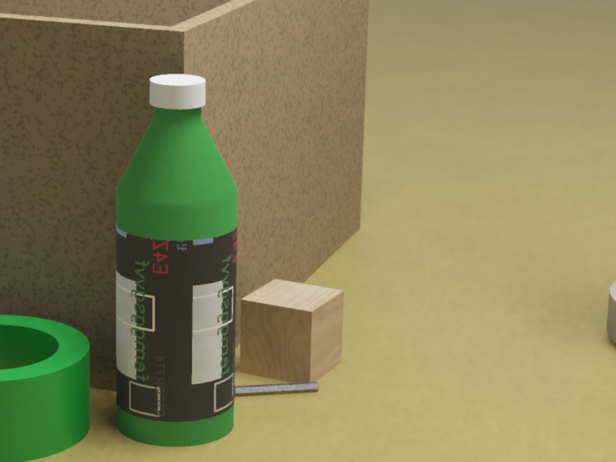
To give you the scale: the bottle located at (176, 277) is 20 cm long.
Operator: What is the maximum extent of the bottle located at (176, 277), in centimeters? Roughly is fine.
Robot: 20 cm
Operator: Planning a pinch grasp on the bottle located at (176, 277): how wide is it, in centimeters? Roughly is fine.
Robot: 6 cm
